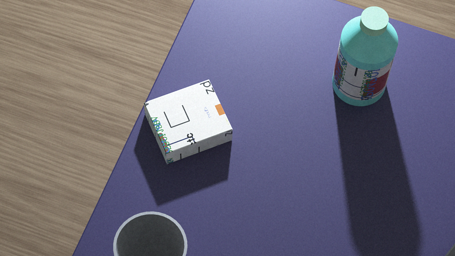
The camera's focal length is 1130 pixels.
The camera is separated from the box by 1.28 m.
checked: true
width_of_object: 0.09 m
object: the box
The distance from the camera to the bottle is 1.33 m.
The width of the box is 0.09 m.
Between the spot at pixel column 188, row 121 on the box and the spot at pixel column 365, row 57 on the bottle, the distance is 0.23 m.
